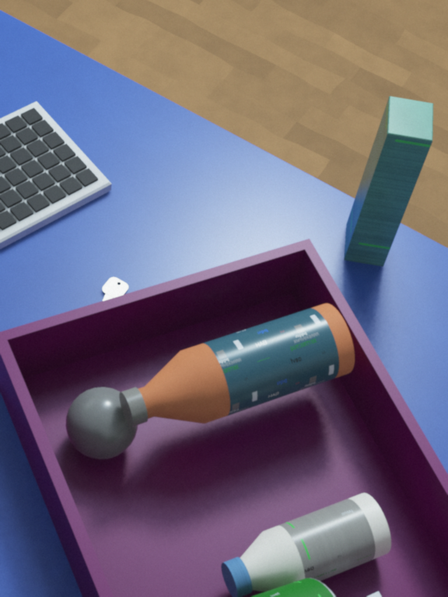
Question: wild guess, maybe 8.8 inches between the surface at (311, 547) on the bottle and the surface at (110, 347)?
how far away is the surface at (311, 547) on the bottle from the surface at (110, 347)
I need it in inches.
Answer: 10.5 inches

